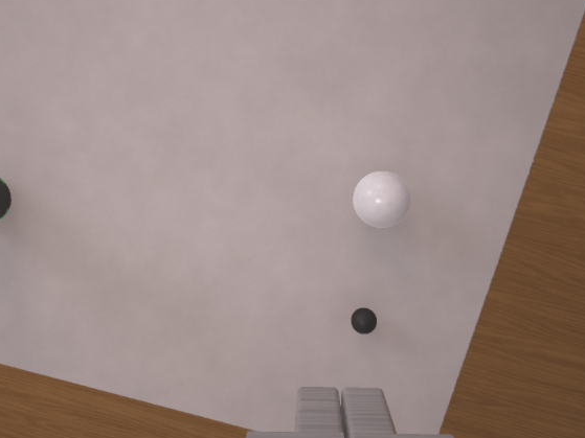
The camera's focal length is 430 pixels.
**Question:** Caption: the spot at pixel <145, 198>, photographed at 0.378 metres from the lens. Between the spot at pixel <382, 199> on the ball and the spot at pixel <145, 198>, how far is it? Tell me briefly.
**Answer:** I get 0.202 metres.

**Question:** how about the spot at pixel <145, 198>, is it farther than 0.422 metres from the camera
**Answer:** No

